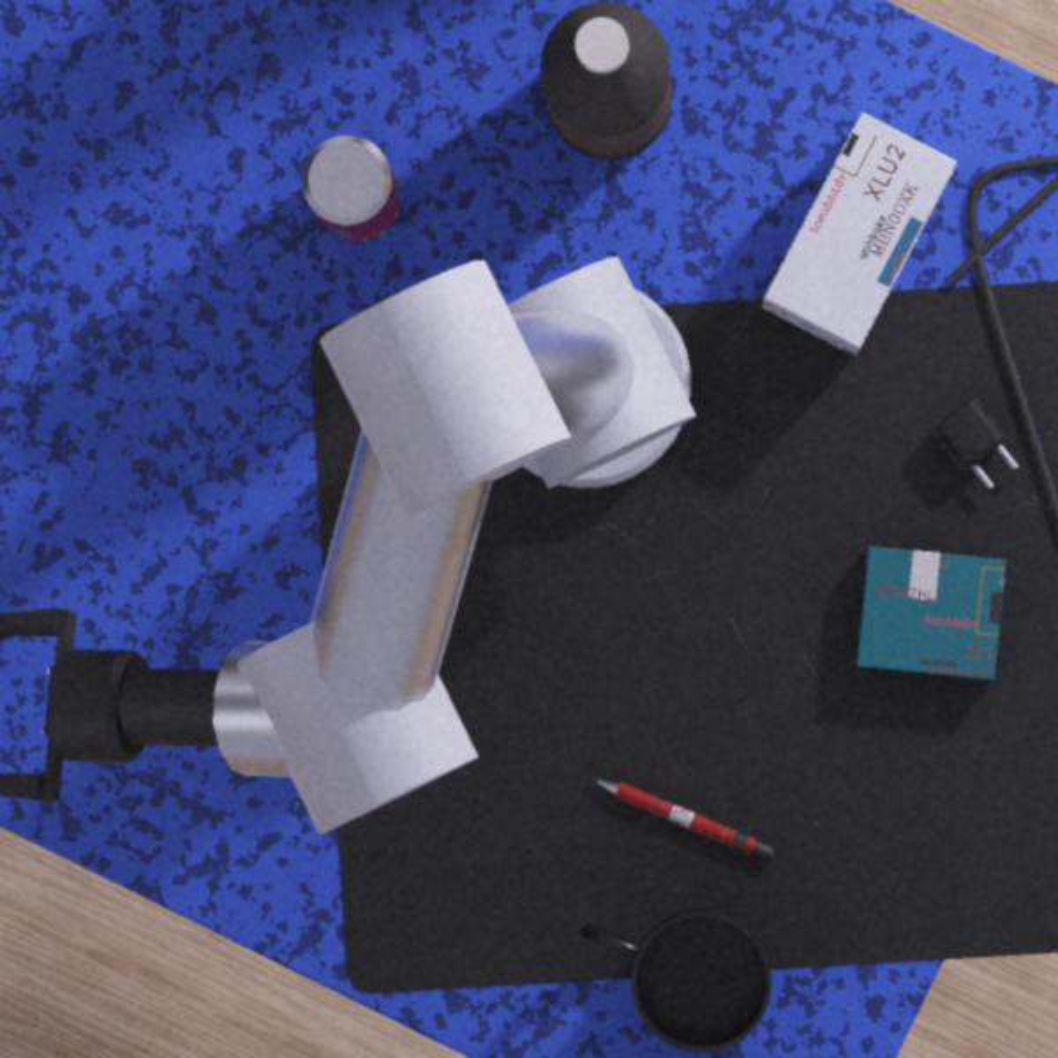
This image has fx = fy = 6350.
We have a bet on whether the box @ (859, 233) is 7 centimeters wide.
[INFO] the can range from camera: 376 centimeters
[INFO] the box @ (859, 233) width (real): 6 centimeters
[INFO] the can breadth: 5 centimeters
